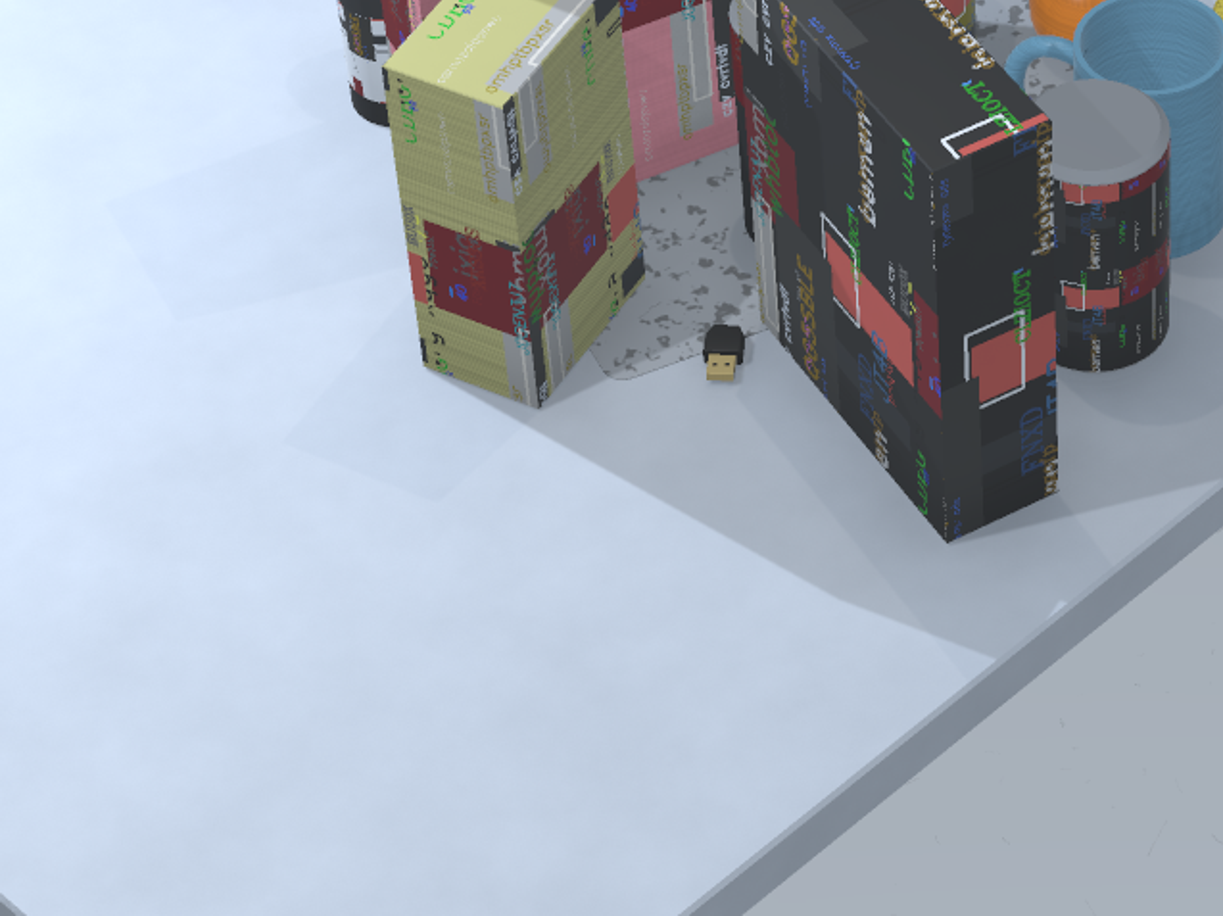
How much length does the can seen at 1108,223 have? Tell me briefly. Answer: Looks like 0.13 m.
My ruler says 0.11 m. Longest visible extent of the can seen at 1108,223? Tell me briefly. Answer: According to the information above, 0.11 m.
